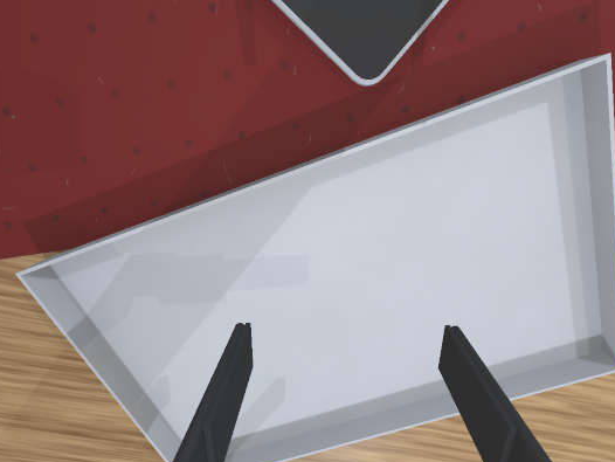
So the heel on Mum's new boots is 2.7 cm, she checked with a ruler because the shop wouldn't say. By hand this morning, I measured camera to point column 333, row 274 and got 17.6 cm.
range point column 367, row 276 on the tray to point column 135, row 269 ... 14 cm
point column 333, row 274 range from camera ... 17.6 cm
